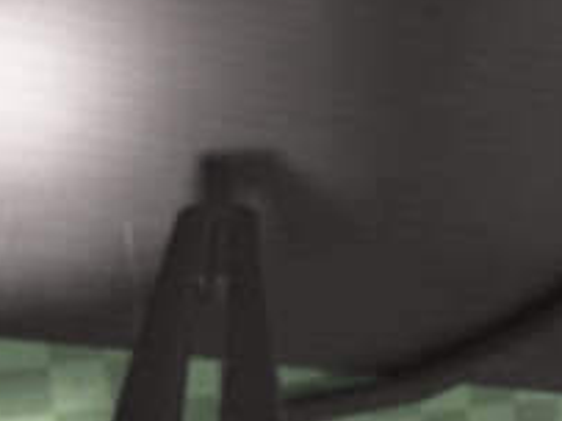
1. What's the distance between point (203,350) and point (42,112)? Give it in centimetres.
6.2 cm.
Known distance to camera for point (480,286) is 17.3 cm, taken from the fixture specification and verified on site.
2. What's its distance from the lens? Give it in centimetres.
17.3 cm.
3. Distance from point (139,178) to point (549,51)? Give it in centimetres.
8.9 cm.
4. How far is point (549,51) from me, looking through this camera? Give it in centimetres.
15.4 cm.
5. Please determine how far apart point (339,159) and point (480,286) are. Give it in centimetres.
4.6 cm.
